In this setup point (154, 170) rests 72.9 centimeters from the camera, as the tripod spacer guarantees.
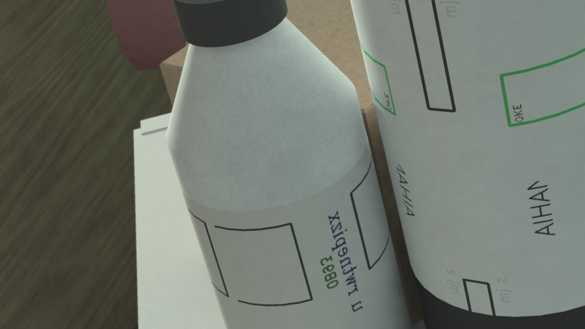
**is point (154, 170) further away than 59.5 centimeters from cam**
yes

